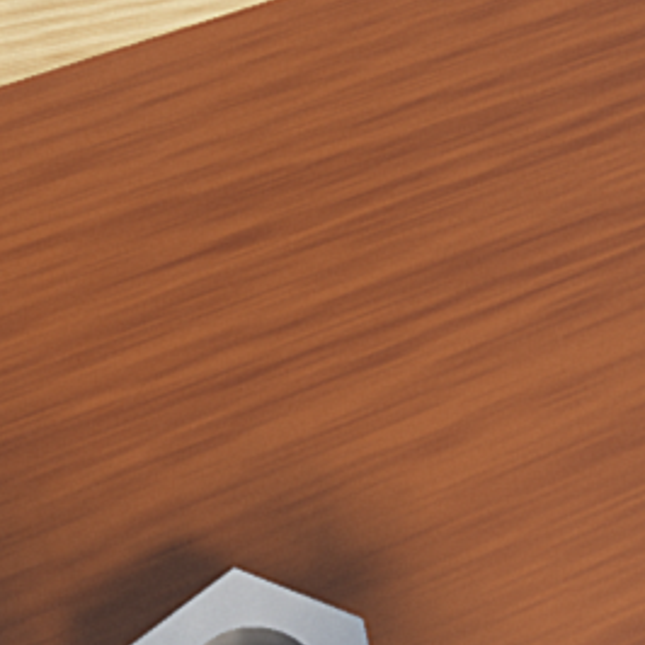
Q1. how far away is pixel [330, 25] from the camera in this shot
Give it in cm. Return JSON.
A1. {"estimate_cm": 24.9}

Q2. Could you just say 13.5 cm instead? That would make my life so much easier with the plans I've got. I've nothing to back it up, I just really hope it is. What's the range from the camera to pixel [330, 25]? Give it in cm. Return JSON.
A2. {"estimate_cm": 24.9}

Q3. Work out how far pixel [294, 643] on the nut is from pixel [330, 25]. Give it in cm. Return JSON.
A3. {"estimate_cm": 16.8}

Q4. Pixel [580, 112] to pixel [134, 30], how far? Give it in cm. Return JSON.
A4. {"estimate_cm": 11.6}

